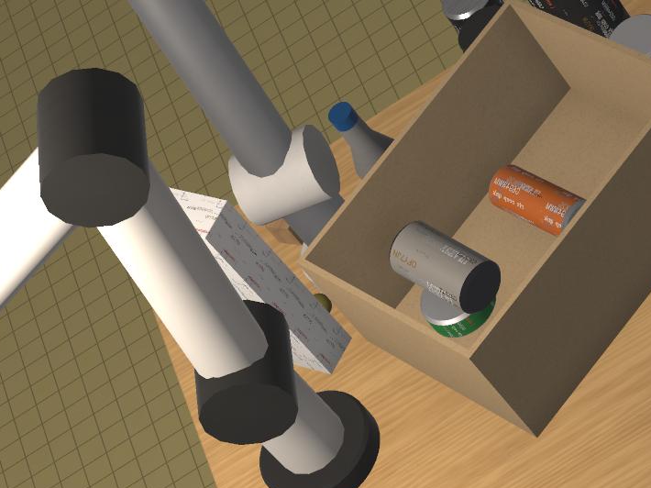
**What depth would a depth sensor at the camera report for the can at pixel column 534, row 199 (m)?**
3.51 m

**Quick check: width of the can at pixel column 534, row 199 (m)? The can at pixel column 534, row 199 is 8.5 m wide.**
About 0.05 m, going by the photo. Is 8.5 m a typo?

